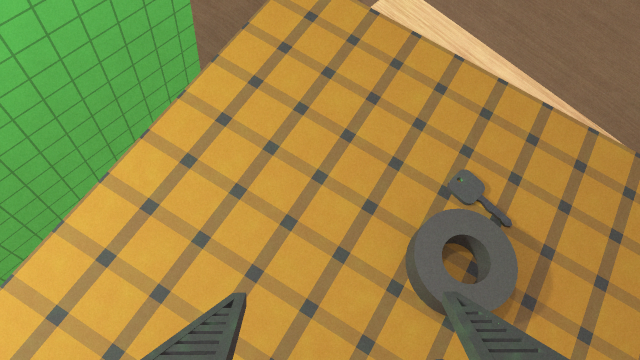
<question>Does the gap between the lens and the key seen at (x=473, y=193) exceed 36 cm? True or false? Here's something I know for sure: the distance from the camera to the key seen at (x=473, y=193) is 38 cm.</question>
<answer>true</answer>
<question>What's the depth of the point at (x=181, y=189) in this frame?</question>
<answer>approx. 35.4 cm</answer>
